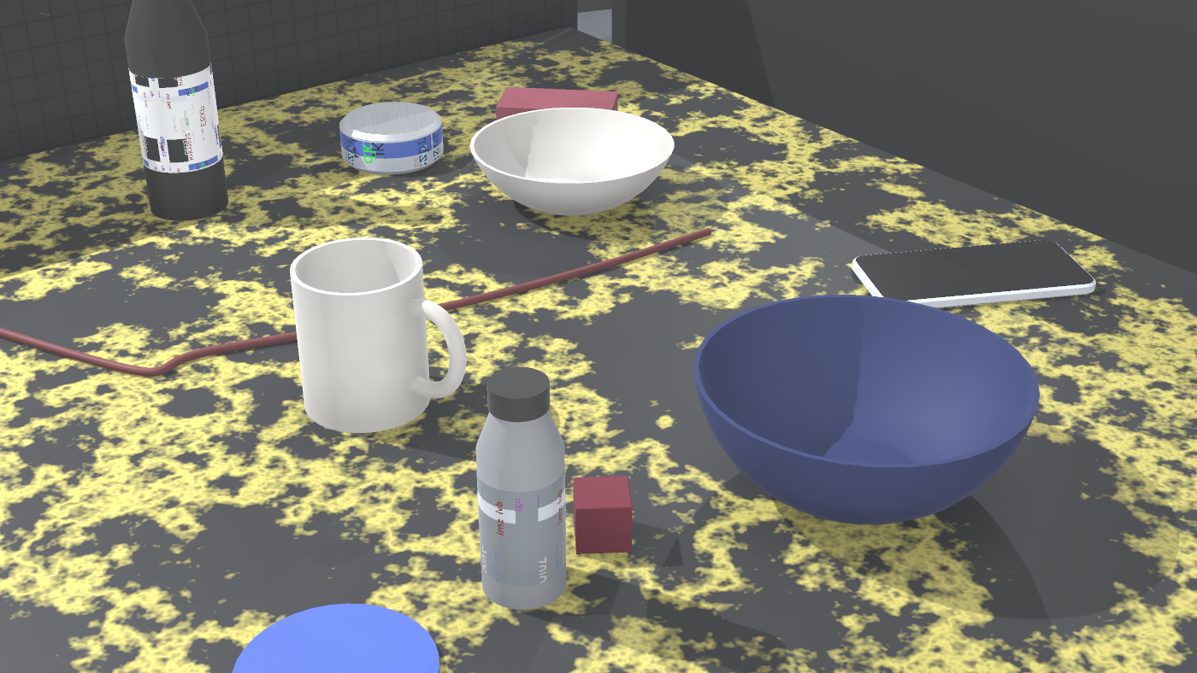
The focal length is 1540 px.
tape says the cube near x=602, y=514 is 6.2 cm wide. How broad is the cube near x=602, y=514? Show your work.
Physical size: about 6.2 cm (from the question)
There's nothing to calculate: the width is 6.2 cm.
